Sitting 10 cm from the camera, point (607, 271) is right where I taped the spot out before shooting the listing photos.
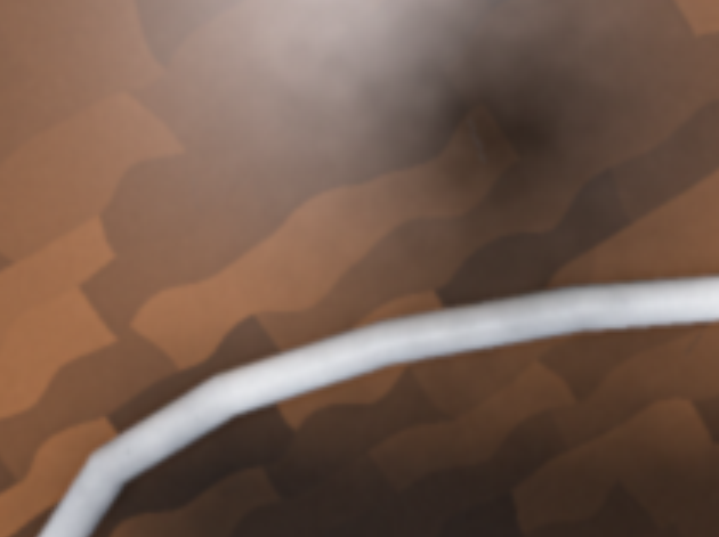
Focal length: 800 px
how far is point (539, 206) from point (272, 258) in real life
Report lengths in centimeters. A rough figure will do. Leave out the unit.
3

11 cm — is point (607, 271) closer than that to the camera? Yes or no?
Yes.

